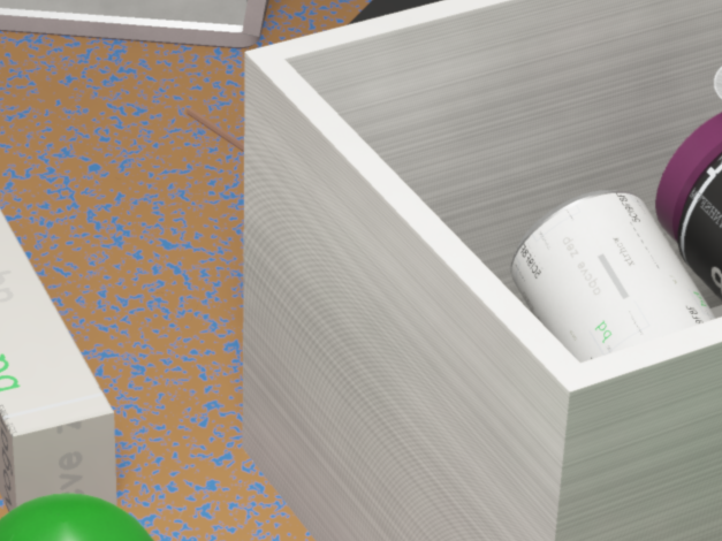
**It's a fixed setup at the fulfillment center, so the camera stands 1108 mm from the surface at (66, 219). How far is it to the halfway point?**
554 mm

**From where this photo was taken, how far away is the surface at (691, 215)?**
942 mm

